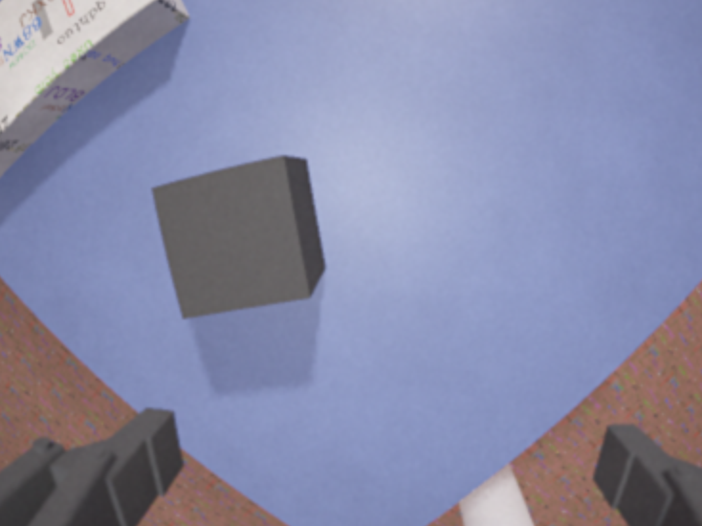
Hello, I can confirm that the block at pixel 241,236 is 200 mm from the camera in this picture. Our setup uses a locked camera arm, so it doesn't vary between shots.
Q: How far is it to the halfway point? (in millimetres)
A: 100 mm
